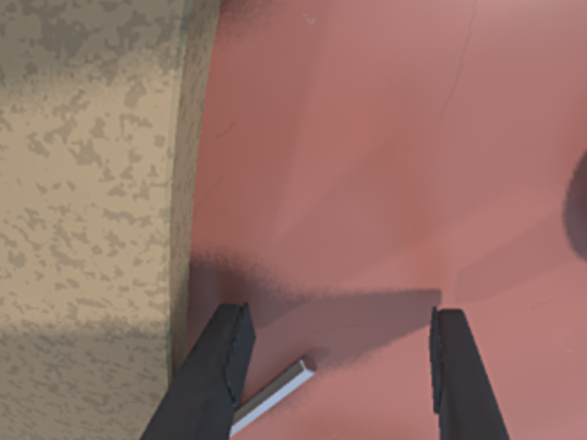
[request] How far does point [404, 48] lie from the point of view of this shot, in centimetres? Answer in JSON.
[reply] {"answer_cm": 7.3}
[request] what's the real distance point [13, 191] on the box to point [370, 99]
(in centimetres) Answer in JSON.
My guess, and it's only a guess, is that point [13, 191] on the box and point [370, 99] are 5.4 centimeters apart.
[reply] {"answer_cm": 5.9}
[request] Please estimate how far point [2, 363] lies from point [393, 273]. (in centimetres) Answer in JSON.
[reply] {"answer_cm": 9}
